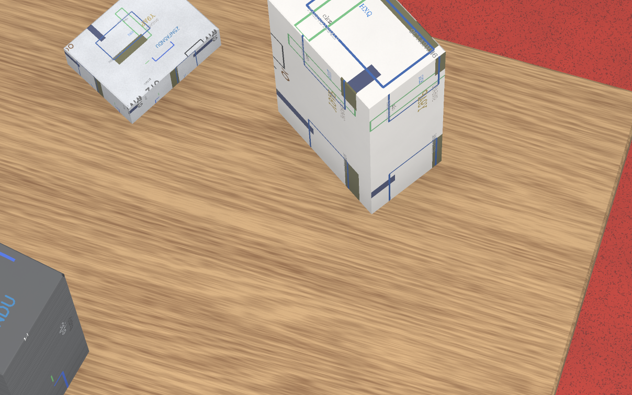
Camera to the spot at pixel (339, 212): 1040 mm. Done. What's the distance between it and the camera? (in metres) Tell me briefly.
It's 1.04 m away.

